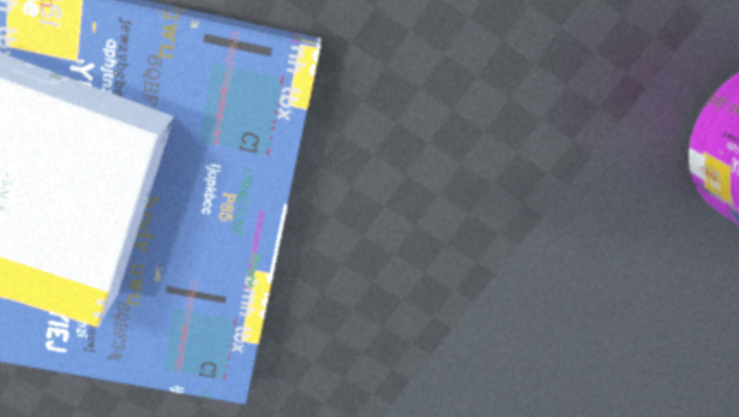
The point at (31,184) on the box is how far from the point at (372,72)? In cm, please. roughly 12.5 centimeters
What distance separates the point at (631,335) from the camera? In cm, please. roughly 30.8 centimeters
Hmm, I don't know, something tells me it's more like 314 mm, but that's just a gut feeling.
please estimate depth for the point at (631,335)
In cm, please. roughly 30.8 centimeters
